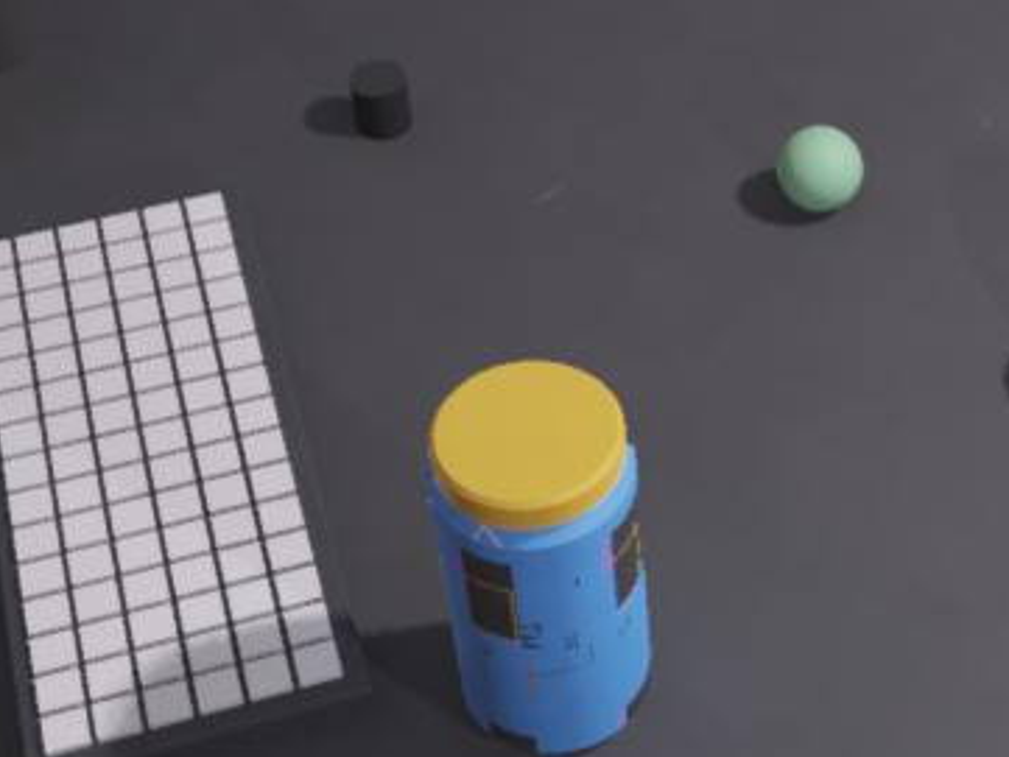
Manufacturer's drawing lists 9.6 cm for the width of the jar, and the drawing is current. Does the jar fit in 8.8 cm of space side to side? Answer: No
